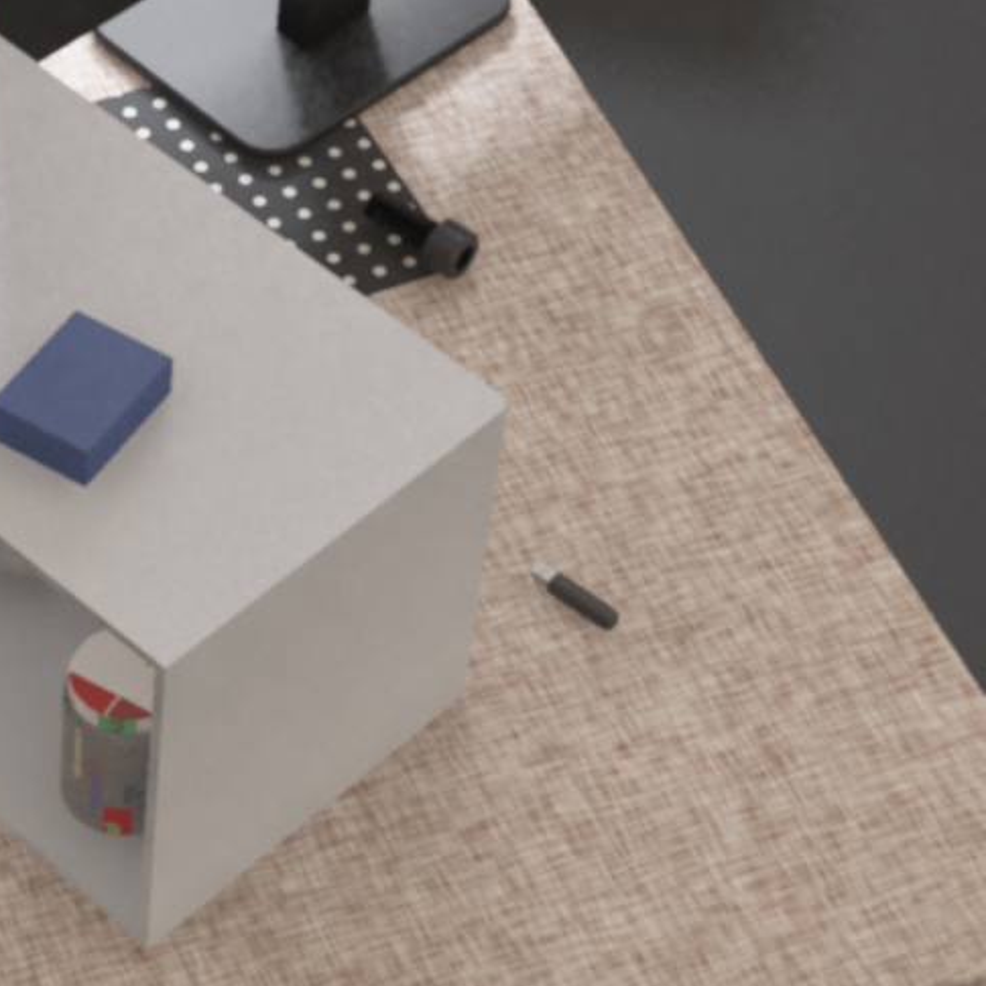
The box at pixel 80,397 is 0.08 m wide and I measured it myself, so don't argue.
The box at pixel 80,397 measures 0.08 m across.
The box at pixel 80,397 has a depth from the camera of 1.96 m.
